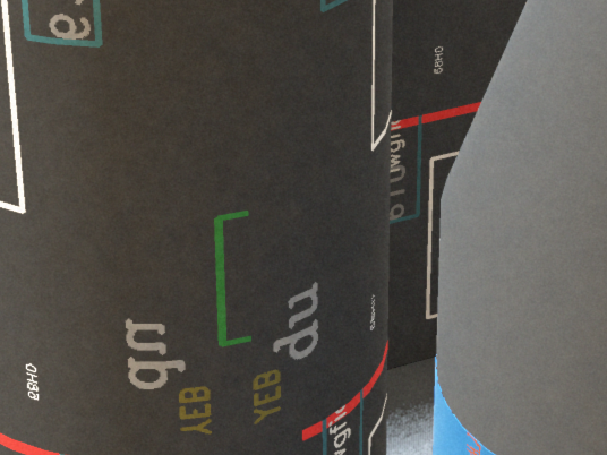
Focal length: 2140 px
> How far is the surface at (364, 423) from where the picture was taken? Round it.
Roughly 14 inches.
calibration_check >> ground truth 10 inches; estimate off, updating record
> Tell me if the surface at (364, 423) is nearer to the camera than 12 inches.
yes
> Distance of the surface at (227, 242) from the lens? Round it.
9 inches from the camera.
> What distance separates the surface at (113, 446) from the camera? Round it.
The depth is 9 inches.
